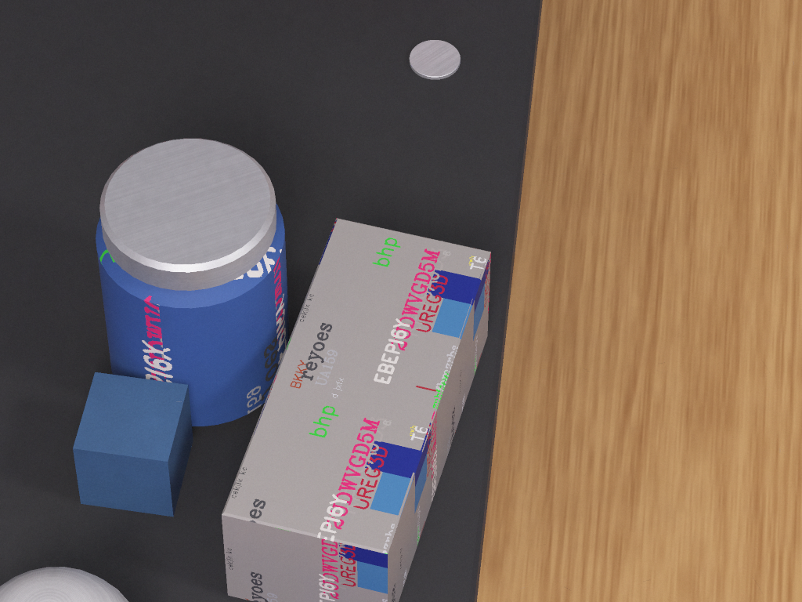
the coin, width Around 2.2 cm, I'd say.
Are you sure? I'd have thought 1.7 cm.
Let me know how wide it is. 2.2 cm wide.
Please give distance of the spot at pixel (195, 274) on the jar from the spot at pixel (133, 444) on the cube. roughly 7.4 cm
